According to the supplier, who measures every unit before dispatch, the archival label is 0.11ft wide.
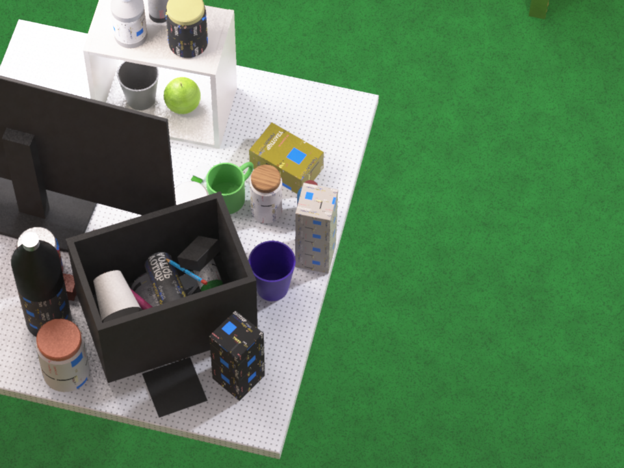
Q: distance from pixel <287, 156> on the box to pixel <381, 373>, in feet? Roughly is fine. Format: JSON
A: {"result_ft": 3}
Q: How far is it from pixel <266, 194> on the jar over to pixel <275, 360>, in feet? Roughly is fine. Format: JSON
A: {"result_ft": 1}
